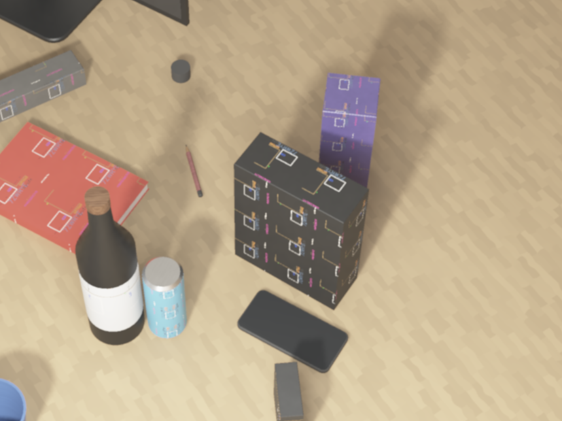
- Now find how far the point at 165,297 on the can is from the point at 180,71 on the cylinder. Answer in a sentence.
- My estimate is 0.46 metres.
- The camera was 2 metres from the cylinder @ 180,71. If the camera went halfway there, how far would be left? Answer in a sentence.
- Going by the figure you gave, it's 1 metre.
